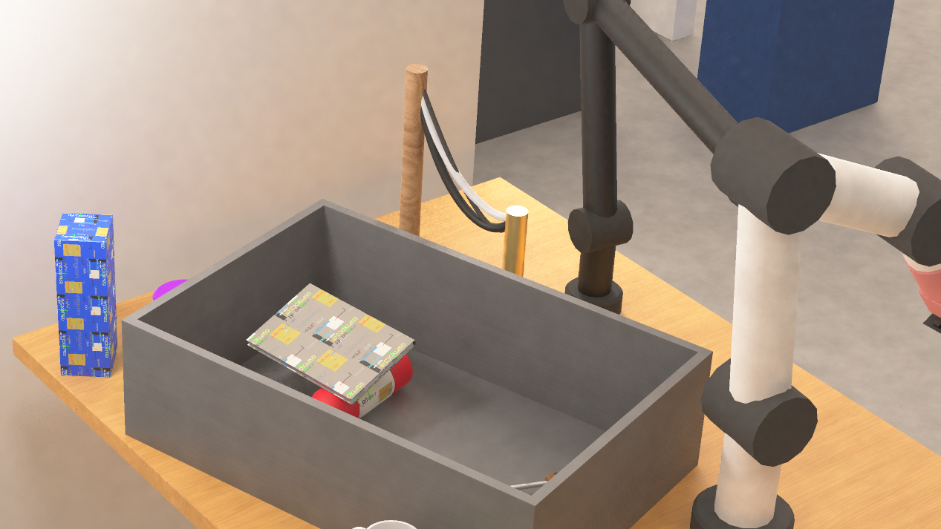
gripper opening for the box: 0.07 meters.
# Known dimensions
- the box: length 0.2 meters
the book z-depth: 2.55 meters.
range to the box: 2.56 meters.
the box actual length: 0.2 meters.
